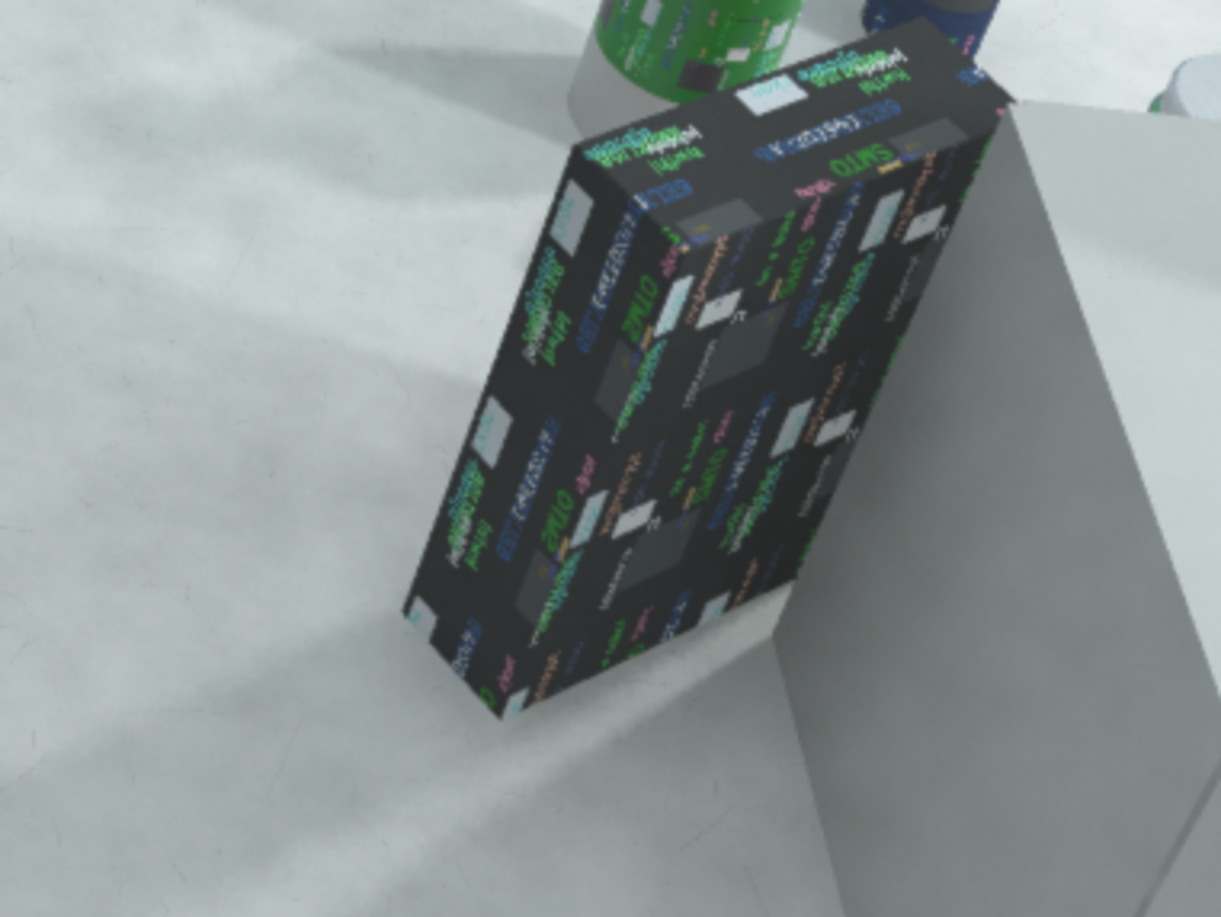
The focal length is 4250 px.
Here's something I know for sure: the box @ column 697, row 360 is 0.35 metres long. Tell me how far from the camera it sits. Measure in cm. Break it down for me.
True size = 35.0 cm (as stated)
Edges: (519, 710), (832, 50)
Apparent size = sqrt((832 - 519)^2 + (710 - 50)^2) = 730 px
Depth = focal length * true size / apparent size = 4250 * 35.0 / 730 = 203.8 cm
